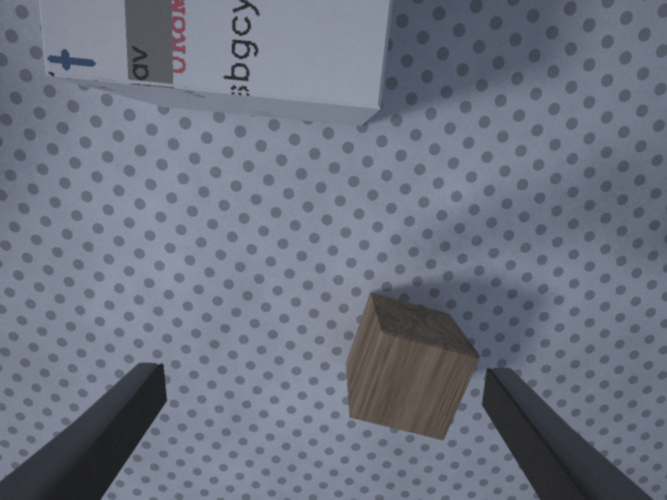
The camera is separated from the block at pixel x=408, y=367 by 12.5 centimetres.
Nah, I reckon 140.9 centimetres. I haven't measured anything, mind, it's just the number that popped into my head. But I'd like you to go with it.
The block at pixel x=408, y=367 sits 12.5 centimetres from the camera.
